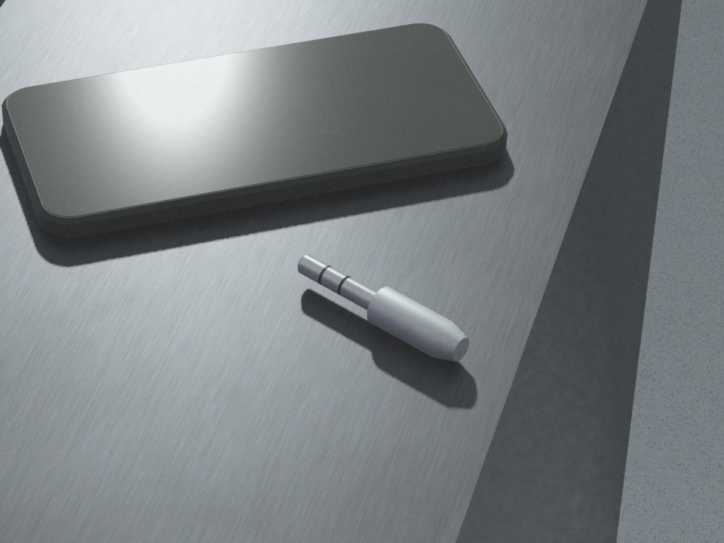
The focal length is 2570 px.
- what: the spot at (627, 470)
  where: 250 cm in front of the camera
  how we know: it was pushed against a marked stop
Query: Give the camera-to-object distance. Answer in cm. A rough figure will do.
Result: 250
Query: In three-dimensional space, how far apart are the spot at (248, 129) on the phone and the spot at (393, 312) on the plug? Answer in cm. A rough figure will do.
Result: 9
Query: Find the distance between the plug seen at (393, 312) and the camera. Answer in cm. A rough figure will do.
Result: 70
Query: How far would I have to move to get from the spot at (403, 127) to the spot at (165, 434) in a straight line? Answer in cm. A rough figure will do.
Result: 14
